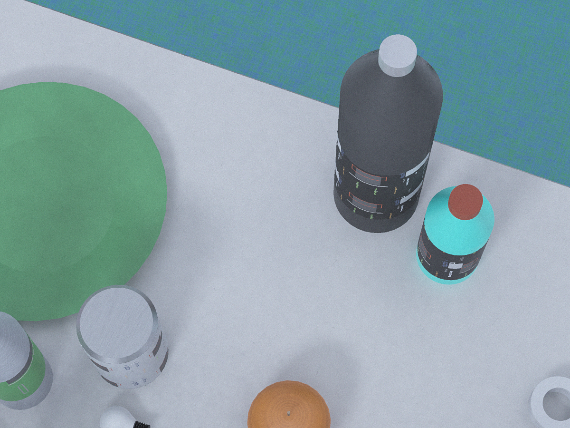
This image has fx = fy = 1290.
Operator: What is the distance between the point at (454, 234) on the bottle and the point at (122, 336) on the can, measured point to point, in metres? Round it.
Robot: 0.31 meters
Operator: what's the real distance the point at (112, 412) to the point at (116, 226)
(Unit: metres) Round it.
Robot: 0.2 meters
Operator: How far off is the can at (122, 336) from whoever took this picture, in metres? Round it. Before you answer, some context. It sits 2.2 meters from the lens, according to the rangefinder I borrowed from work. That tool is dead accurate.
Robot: 2.2 meters
